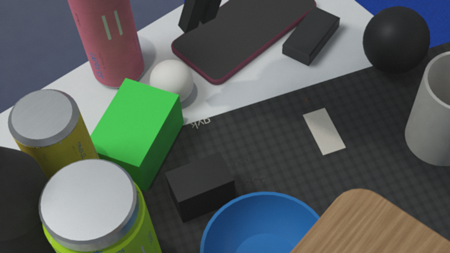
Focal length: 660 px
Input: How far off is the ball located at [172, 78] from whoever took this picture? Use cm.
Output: About 62.4cm.
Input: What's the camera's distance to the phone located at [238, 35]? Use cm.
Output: About 69cm.
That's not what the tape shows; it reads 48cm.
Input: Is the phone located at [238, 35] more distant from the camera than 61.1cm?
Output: No.
